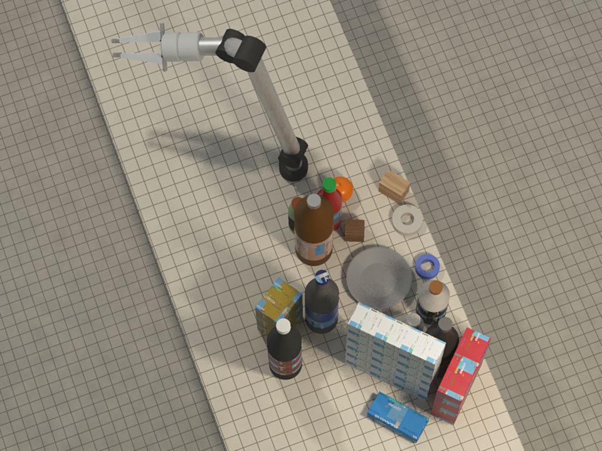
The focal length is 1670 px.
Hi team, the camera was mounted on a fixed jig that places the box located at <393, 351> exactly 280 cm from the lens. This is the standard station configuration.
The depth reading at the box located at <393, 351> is 280 cm.
